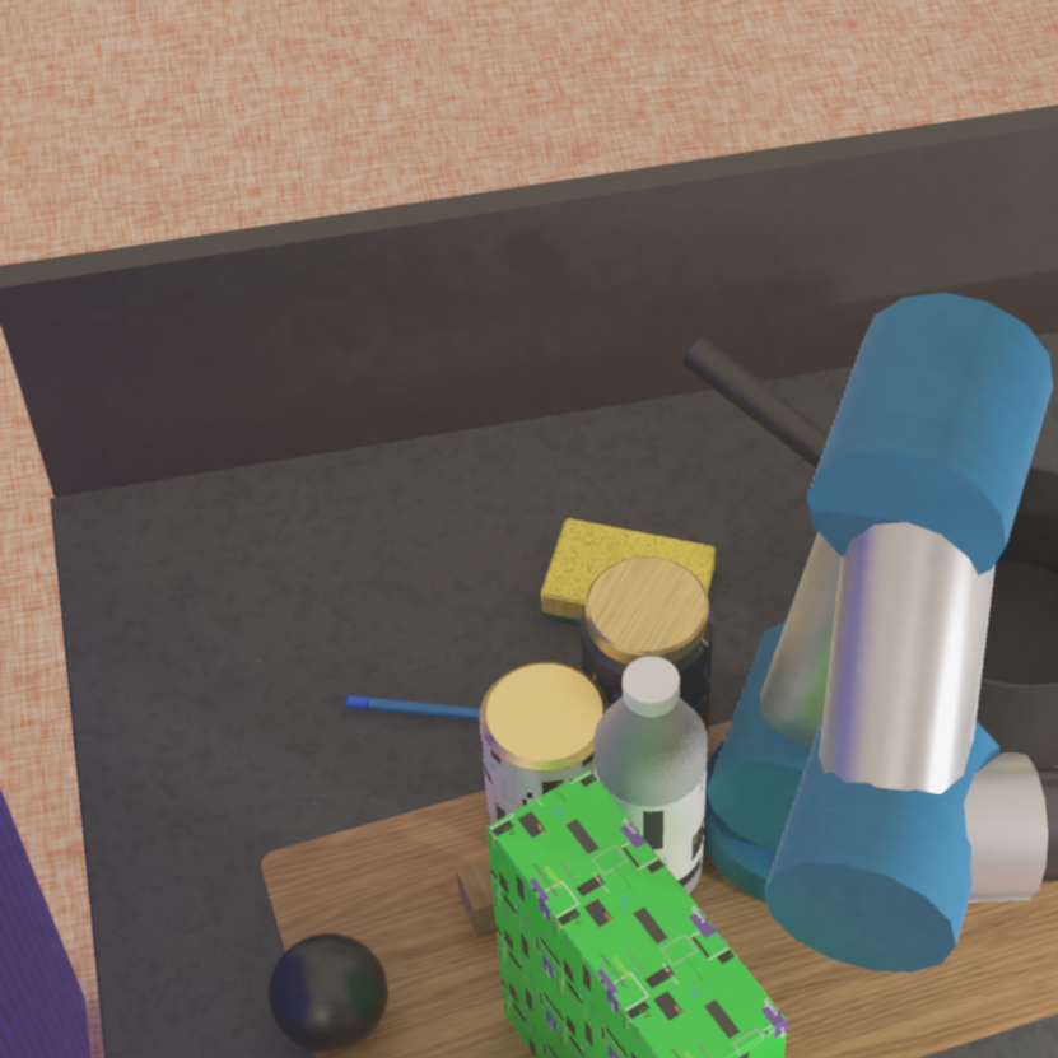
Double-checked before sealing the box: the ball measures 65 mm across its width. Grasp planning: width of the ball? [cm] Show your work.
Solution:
True span ~ 6.5 cm (from the question)
So the width is 6.5 cm.
